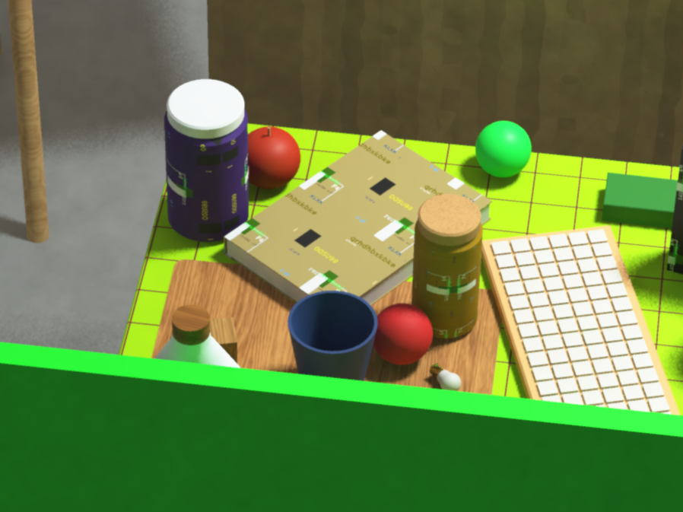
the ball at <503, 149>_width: 5 centimeters
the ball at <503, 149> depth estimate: 290 centimeters
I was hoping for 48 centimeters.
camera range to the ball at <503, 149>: 290 centimeters
